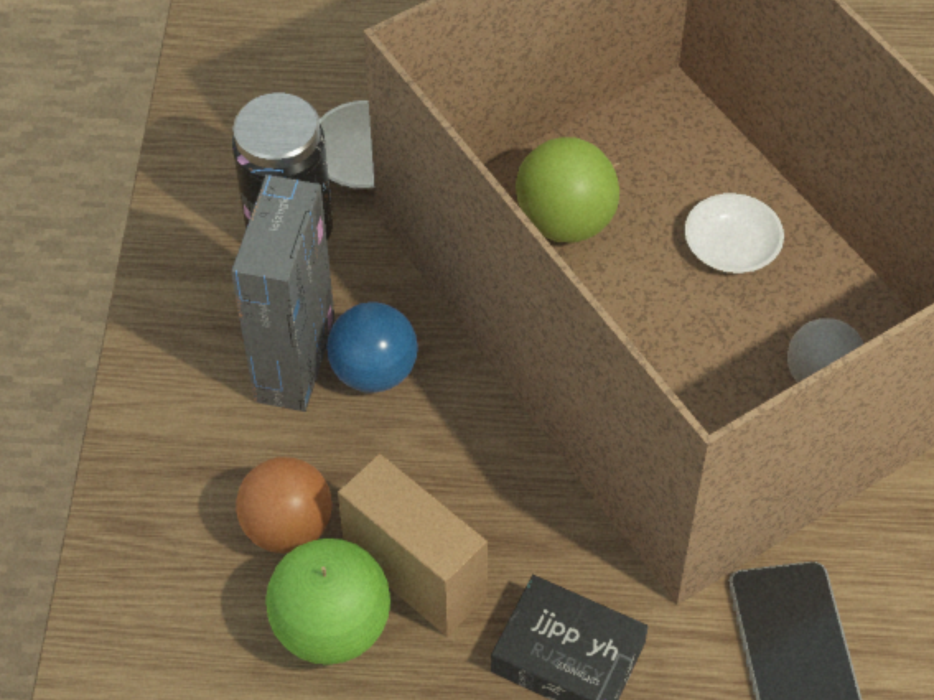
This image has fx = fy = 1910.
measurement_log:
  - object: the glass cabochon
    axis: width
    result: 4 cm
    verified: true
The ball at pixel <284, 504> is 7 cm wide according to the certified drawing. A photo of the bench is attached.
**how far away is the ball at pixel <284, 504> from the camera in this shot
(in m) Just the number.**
1.45

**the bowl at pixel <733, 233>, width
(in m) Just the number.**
0.08

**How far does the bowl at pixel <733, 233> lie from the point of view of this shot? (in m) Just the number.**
1.67

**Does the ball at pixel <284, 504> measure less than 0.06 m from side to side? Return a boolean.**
false

